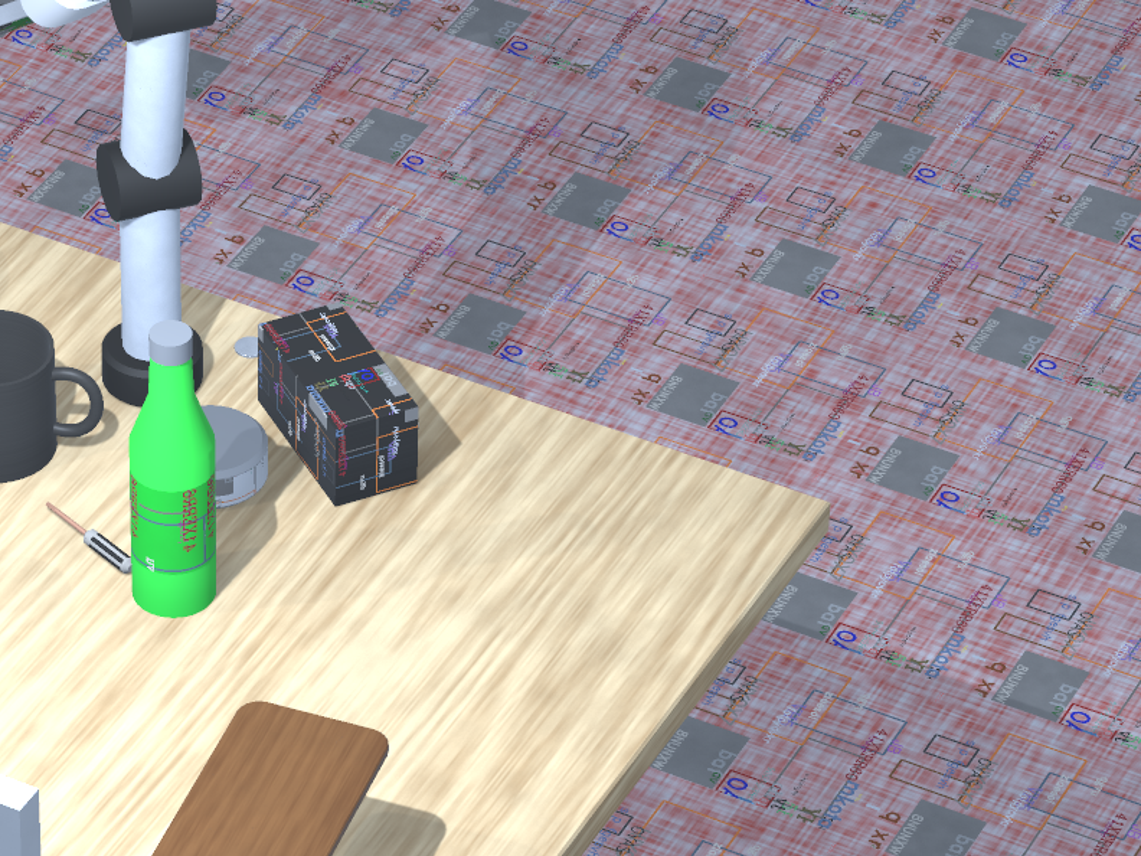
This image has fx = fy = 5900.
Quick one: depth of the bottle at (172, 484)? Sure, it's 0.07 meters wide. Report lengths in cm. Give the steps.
True size ≈ 7.0 cm (from the question)
Edges: (130, 469), (215, 469)
Apparent size = 215 - 130 = 85 px
Distance = focal length · true size / apparent size = 5900 · 7.0 / 85 = 485.9 cm
